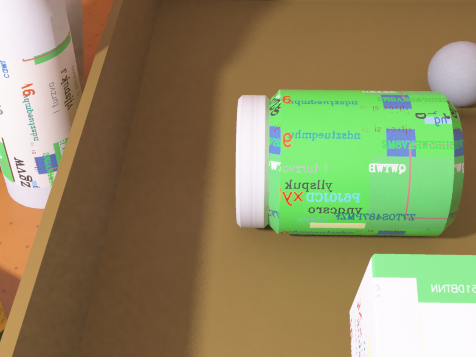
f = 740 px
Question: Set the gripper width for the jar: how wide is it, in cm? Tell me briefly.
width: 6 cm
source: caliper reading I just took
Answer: 6 centimeters, going by the figure you gave.

